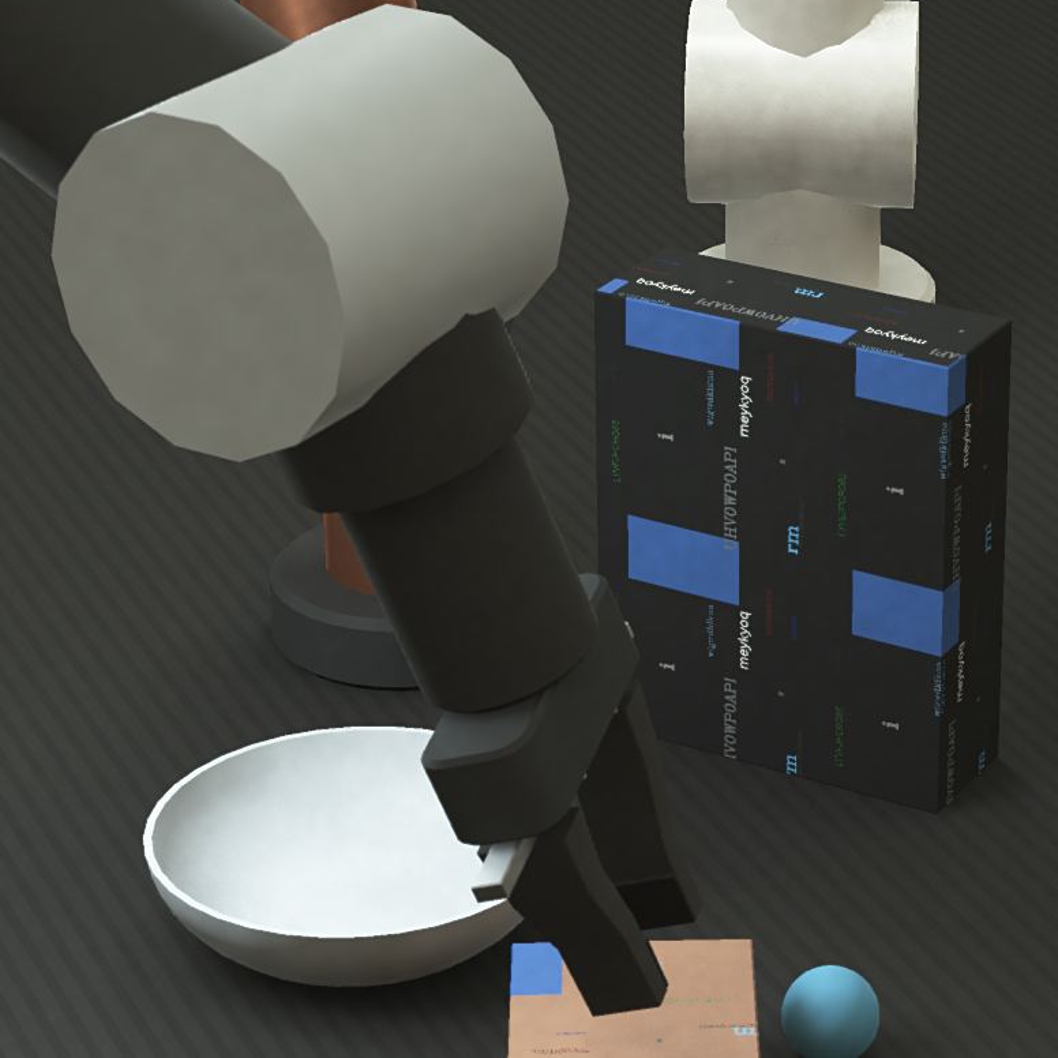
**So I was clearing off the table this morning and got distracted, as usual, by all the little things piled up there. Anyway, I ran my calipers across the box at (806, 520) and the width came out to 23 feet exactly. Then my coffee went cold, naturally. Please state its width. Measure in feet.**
It looks closer to 0.6 feet, so I'd double-check that 23 feet.

